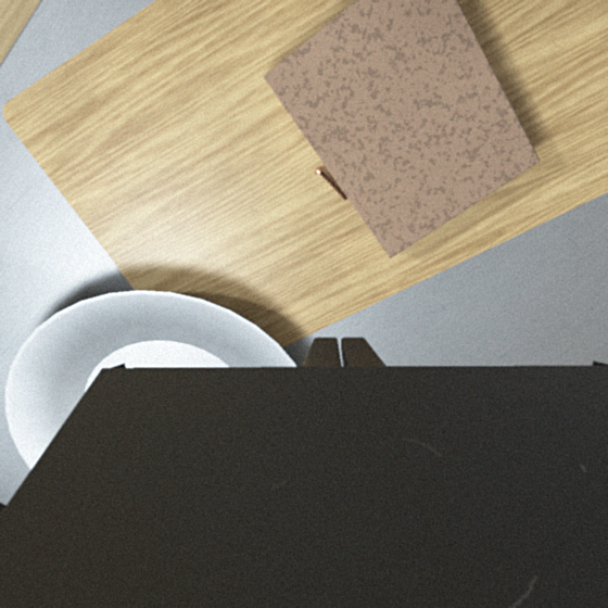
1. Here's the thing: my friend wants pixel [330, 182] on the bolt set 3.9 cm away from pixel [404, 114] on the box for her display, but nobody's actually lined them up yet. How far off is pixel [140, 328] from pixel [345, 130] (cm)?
19.5
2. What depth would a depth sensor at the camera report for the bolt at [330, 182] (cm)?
32.7
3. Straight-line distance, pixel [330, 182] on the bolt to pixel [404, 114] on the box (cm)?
6.1
